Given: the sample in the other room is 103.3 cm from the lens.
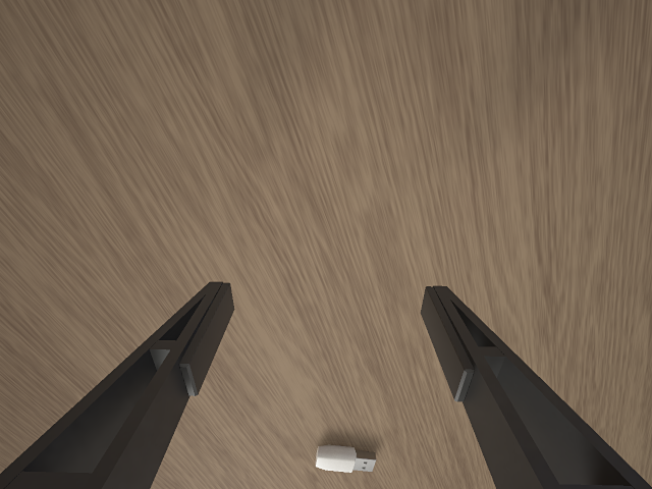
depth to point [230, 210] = 11.2 cm.
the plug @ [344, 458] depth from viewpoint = 16.9 cm.
